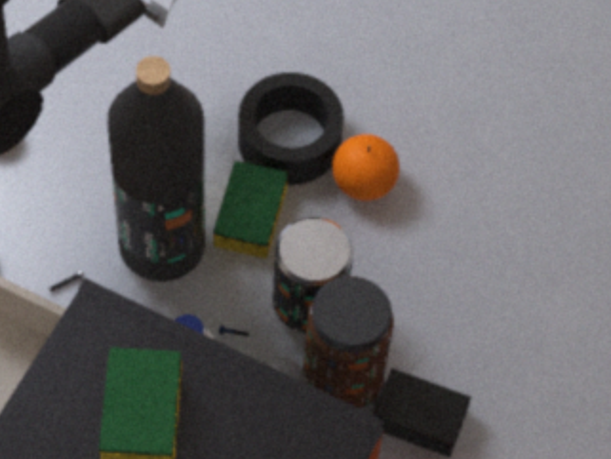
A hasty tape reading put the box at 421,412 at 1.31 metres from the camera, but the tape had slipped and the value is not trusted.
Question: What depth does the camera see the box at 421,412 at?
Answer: 1.75 metres

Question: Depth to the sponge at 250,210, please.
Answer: 1.85 metres

